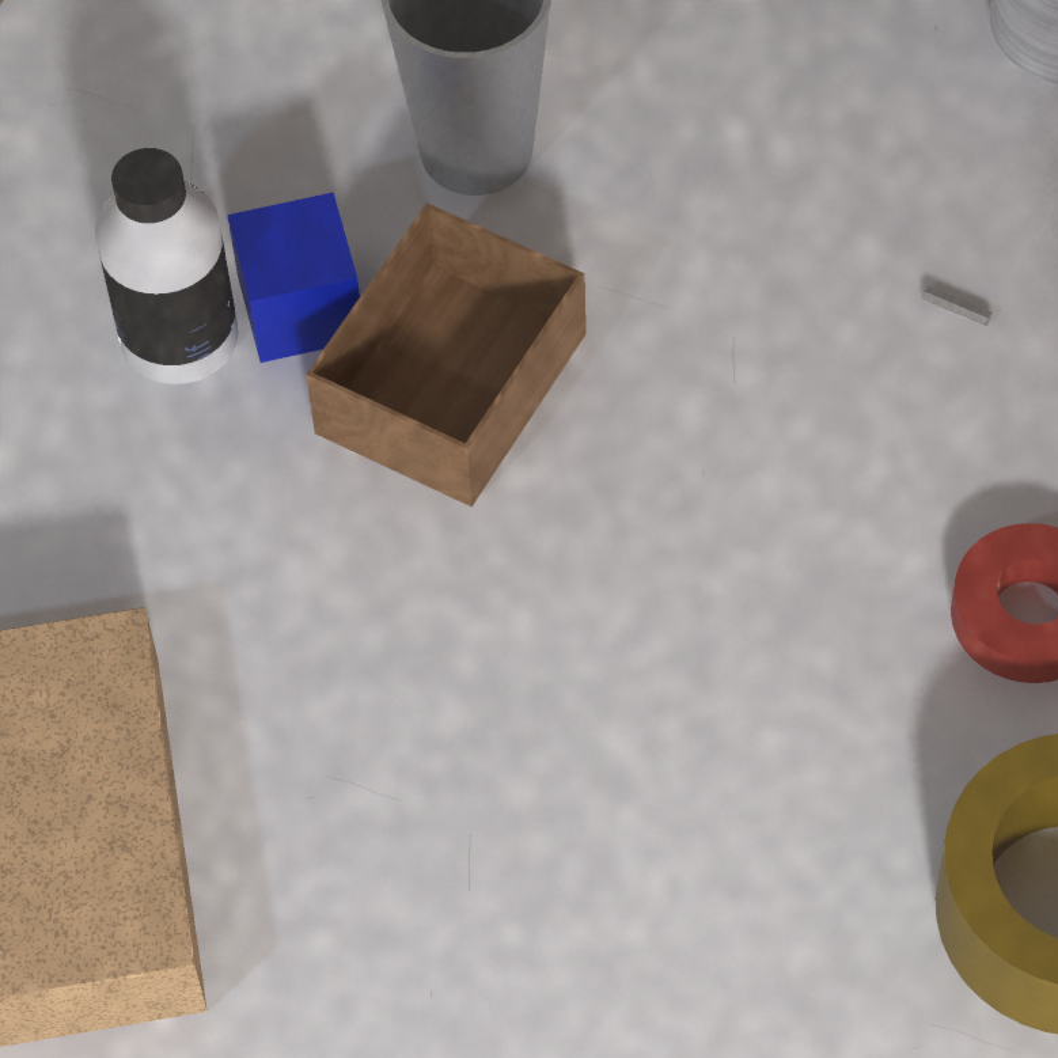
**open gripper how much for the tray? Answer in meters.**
0.09

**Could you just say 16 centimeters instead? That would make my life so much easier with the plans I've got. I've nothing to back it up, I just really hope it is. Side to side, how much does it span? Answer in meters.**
0.09

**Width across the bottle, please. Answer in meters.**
0.05

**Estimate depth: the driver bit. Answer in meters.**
1.59

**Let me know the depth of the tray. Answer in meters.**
1.58

